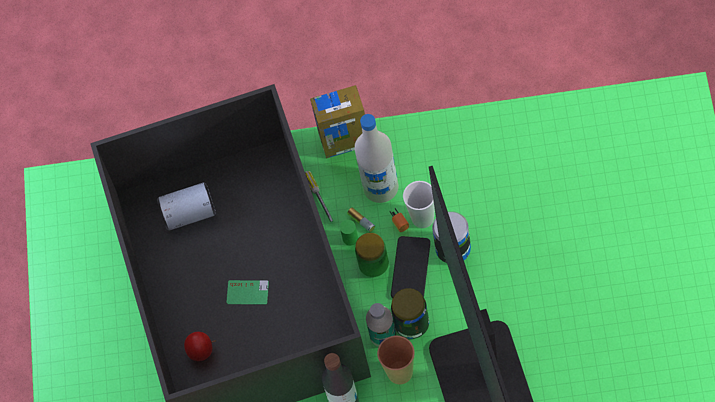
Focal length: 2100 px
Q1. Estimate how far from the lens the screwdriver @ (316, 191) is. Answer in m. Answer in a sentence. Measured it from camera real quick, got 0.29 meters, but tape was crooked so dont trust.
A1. The distance between the lens and the screwdriver @ (316, 191) is 4.47 meters.

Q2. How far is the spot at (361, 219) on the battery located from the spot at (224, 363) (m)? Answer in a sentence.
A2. A string stretched from the spot at (361, 219) on the battery to the spot at (224, 363) would measure 0.42 meters.

